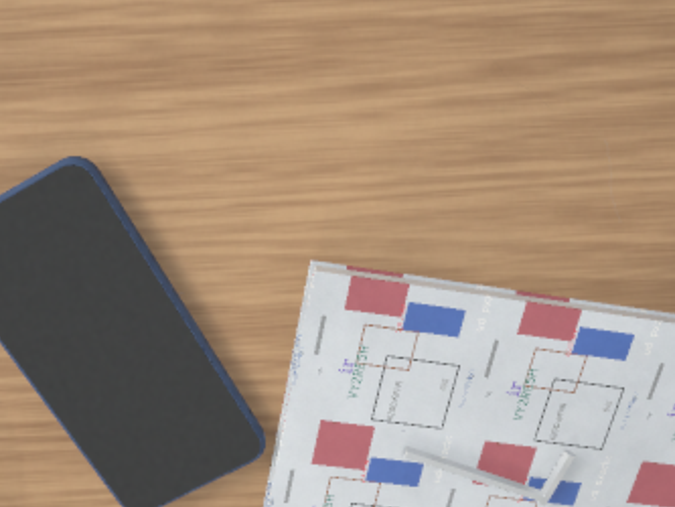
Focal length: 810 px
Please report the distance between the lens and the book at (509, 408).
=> The camera is 335 mm from the book at (509, 408).
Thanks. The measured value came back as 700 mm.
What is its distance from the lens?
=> The camera is 700 mm from the book at (509, 408).
